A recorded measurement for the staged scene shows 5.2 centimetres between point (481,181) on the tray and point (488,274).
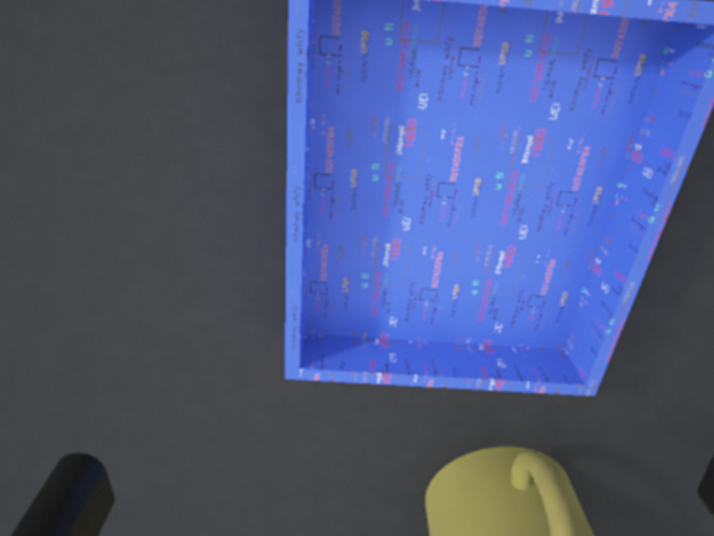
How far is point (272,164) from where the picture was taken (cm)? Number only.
23.6
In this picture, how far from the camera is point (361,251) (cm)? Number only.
25.5
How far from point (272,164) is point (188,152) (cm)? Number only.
4
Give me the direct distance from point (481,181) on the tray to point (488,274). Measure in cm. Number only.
5.2
